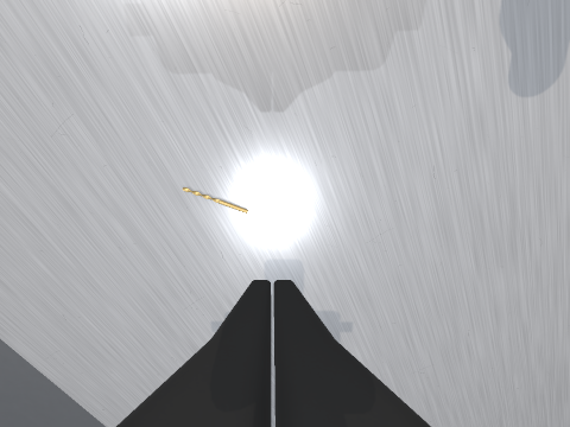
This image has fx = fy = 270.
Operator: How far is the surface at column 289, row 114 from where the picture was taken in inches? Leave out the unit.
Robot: 7.2
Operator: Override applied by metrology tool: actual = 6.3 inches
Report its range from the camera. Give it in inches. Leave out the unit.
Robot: 6.3
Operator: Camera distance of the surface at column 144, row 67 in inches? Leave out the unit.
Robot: 5.7
